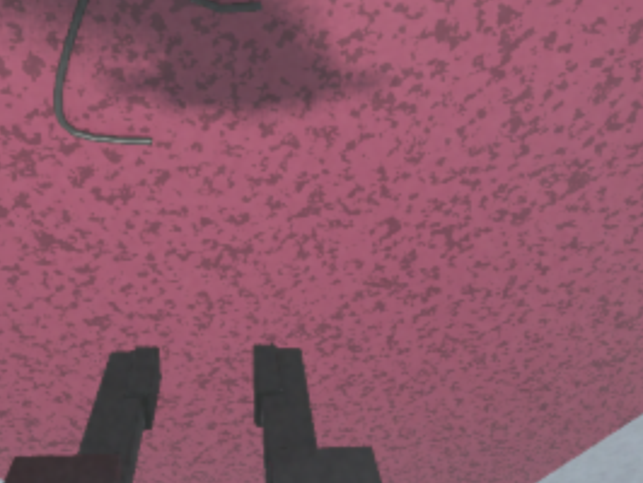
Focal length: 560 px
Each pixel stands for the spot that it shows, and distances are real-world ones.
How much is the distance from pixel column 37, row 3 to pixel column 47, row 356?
35 cm.
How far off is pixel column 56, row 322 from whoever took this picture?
49.3 cm.
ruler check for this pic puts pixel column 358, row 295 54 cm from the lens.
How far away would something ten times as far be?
540 cm.
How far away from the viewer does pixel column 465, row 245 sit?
51.3 cm.
